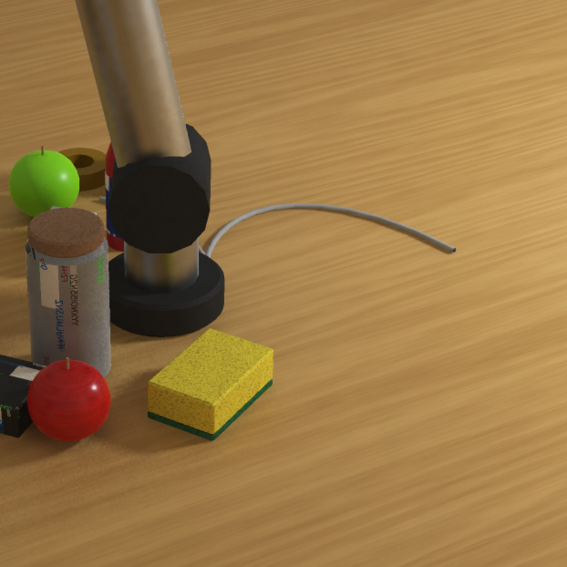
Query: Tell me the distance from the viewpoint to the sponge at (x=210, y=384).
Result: 1.53 meters
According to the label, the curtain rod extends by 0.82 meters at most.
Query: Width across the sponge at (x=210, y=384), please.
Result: 0.08 meters
